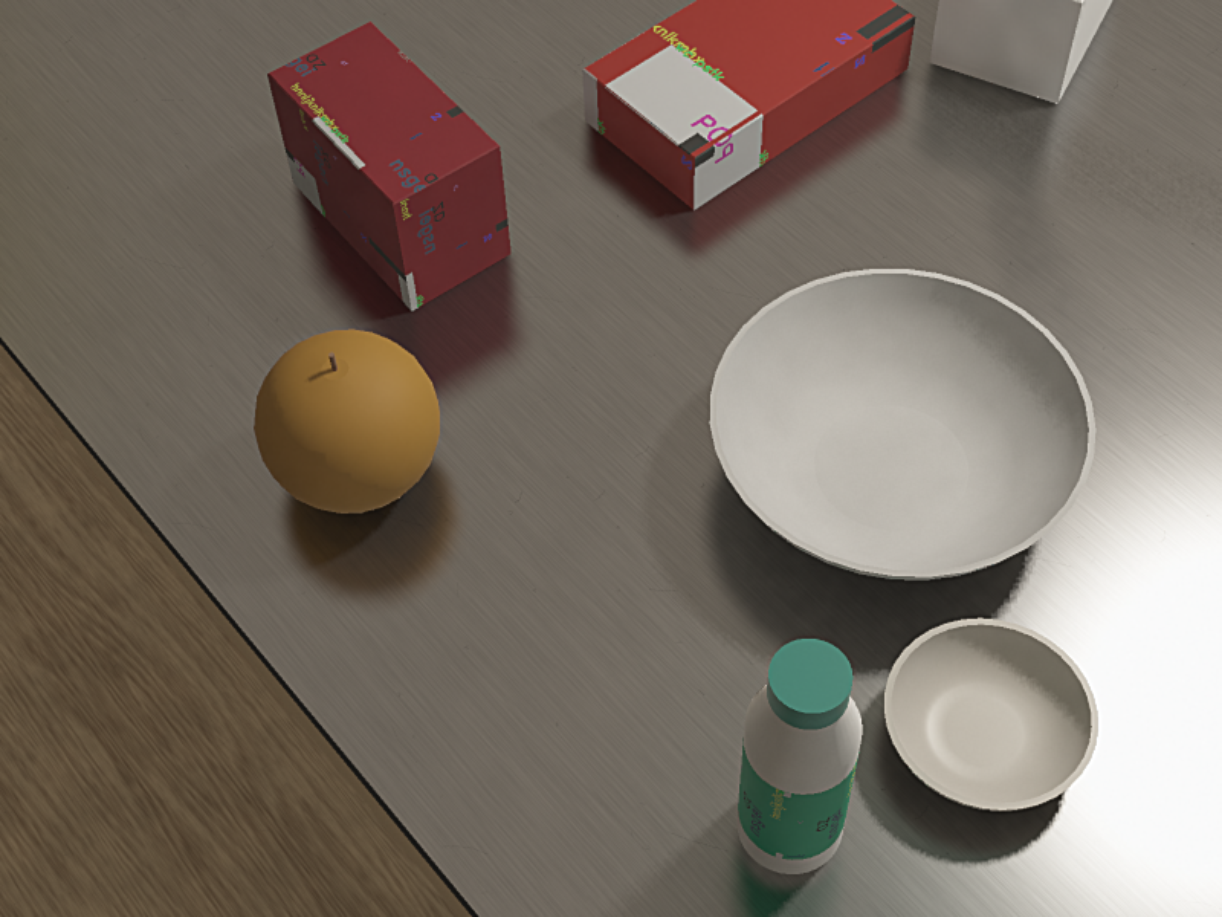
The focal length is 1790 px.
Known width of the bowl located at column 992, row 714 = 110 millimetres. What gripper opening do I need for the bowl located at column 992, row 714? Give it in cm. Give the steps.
True span = 11.0 cm (given)
There's nothing to calculate: the width is 11.0 cm.
